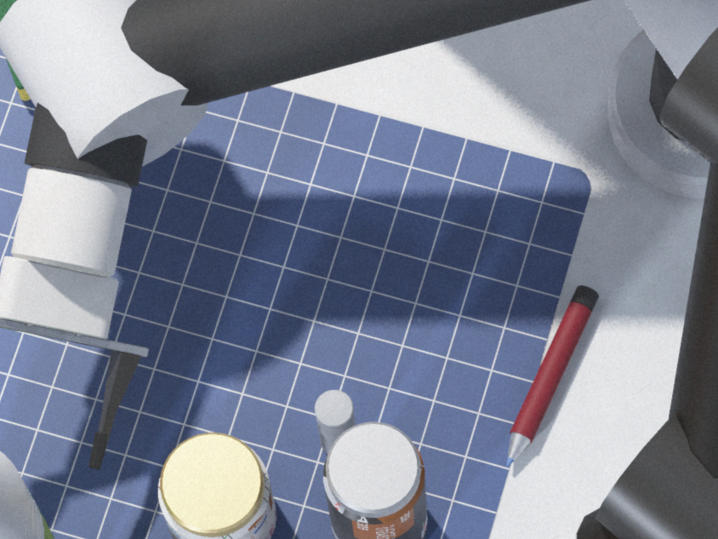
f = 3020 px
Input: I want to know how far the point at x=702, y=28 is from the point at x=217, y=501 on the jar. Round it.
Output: 0.4 m
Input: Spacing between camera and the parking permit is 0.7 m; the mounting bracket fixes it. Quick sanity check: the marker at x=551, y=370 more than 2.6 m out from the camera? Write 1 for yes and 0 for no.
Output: 0
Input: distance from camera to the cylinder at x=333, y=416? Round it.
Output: 2 m
